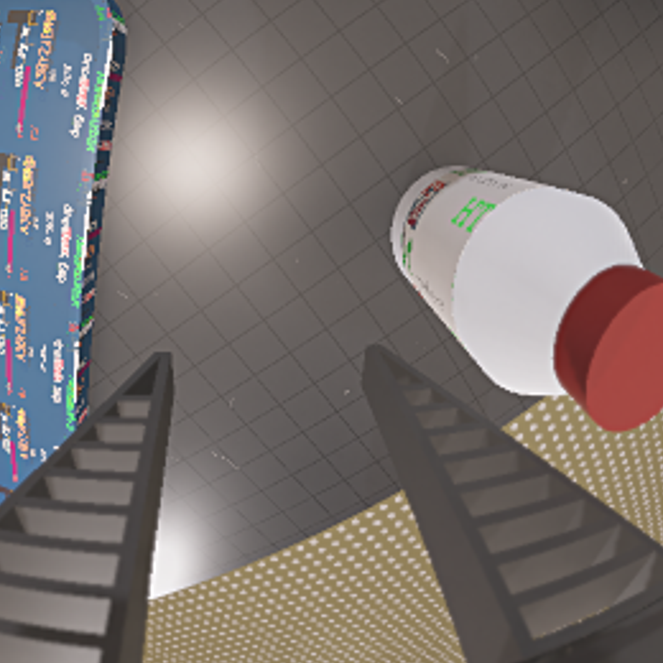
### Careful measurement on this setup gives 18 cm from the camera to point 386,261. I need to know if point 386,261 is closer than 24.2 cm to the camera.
yep

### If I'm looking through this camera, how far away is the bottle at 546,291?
roughly 9.1 cm

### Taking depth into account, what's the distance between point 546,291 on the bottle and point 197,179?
roughly 12.2 cm

